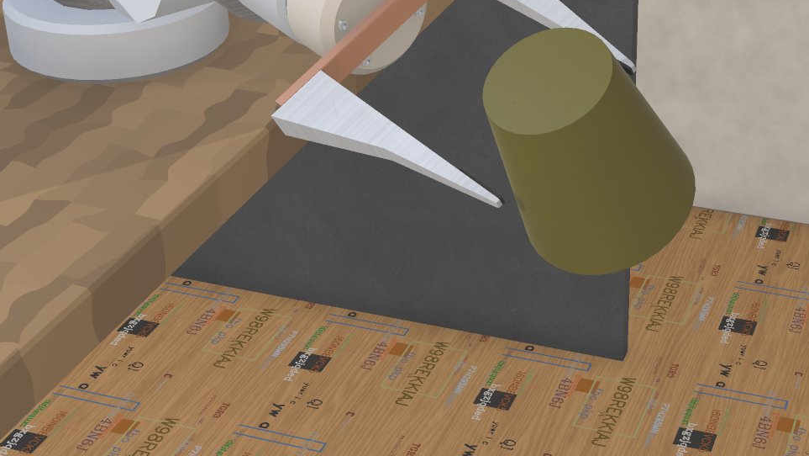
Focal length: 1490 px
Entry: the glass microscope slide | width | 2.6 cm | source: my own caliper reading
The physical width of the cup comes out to 6.4 cm.
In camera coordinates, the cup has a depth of 54.9 cm.
